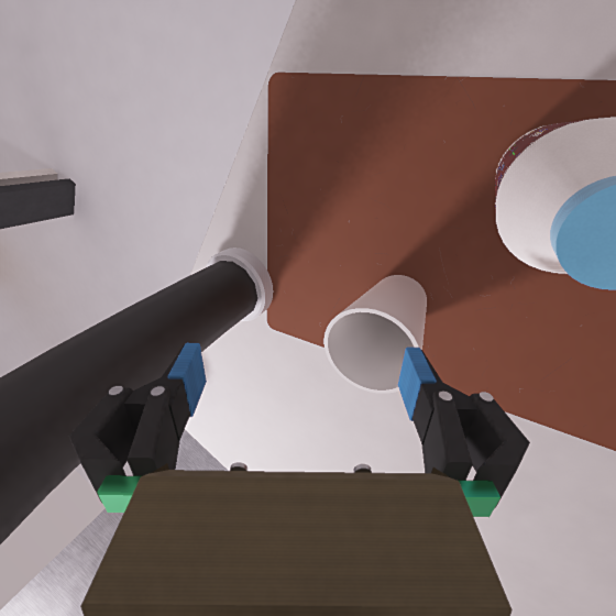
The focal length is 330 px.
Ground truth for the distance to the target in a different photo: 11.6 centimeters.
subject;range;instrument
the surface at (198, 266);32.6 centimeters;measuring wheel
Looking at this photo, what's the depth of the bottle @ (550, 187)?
That's 8.6 centimeters.
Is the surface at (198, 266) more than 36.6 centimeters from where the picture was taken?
no
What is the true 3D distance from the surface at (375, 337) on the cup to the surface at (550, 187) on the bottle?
It comes to 15.7 centimeters.
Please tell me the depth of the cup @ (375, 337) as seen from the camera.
The depth is 23.3 centimeters.
